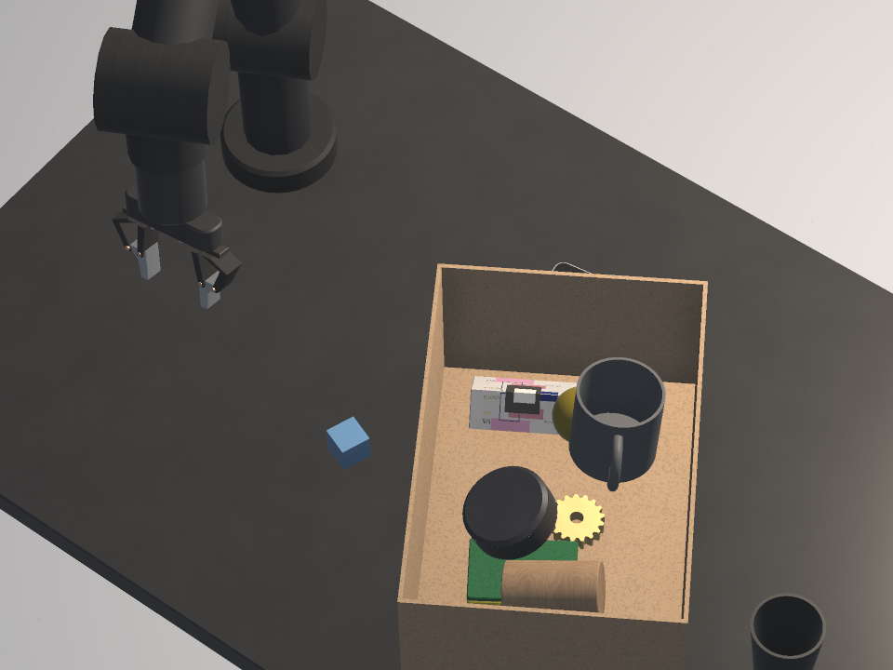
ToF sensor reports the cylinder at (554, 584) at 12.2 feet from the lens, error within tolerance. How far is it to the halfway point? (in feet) 6.1 feet
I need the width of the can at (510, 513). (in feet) 0.3 feet
